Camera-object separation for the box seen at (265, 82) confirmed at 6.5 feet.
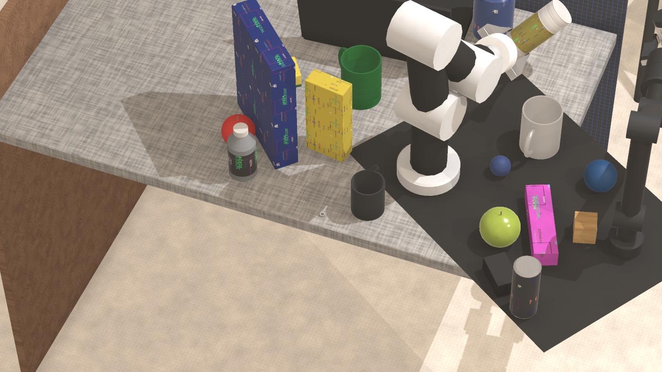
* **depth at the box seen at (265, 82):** 6.5 feet
